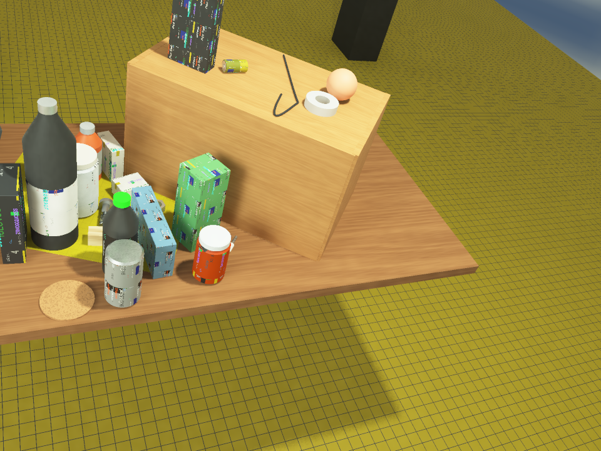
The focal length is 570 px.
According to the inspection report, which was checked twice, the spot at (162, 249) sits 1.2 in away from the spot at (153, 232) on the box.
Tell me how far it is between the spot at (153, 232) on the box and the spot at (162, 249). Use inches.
It comes to 1.2 in.
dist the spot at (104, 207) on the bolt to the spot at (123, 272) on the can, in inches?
Straight line: 8 in.
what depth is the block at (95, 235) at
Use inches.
Depth: 33.7 in.
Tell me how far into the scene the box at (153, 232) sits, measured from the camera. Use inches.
The camera is 32.4 in from the box at (153, 232).
